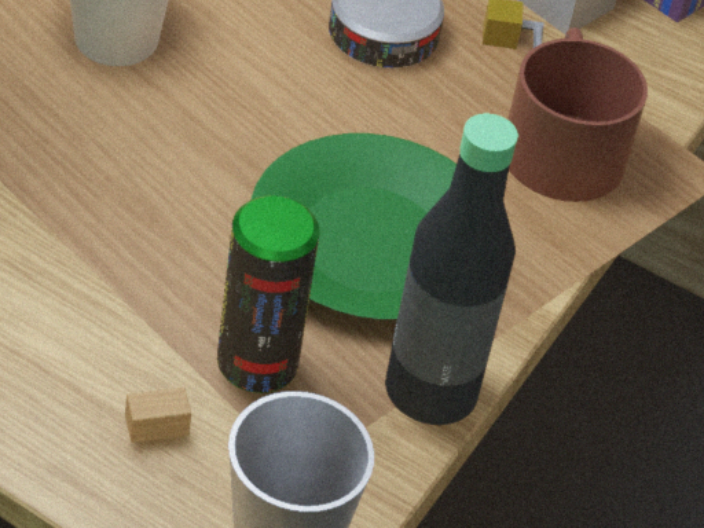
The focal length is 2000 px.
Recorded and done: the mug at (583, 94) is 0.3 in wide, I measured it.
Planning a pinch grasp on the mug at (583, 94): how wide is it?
I think there's been a mix-up: it looks like 0.3ft, not 0.3 in.
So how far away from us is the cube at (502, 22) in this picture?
About 5ft.
